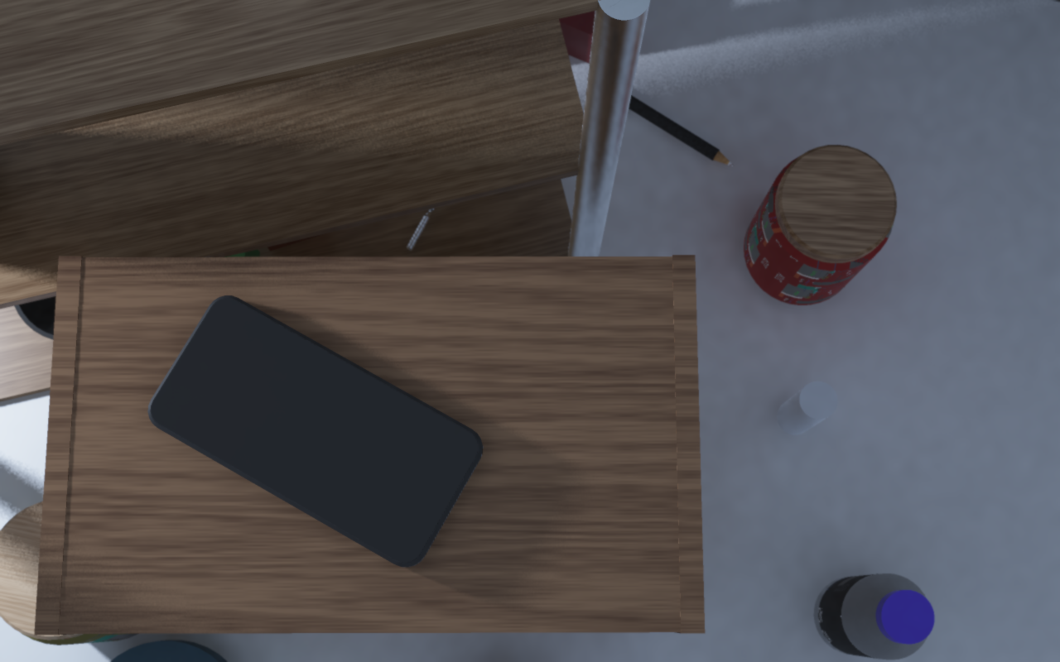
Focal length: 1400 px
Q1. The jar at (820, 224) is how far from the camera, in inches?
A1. Roughly 33.2 inches.

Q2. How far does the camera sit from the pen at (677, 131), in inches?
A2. 38.5 inches from the camera.

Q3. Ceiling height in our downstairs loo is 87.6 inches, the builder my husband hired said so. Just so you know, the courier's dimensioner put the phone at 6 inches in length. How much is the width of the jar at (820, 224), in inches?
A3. 3.2 inches wide.

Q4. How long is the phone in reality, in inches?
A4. I'll go with the given 6 inches.

